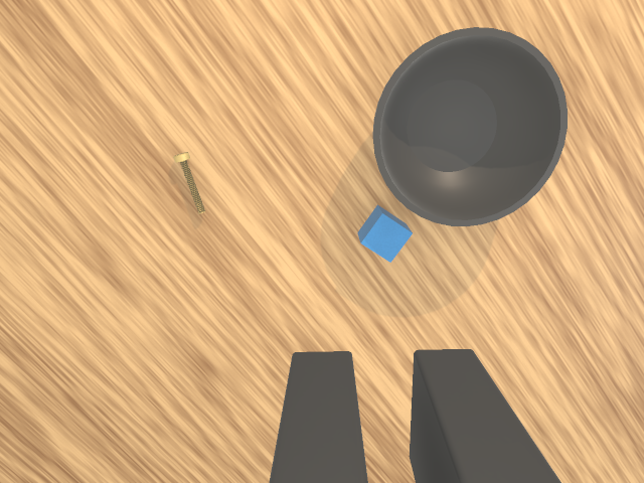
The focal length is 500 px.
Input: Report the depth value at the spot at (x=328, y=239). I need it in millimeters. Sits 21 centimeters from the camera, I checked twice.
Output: 210 millimeters
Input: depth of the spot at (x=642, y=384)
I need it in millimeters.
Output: approx. 235 millimeters
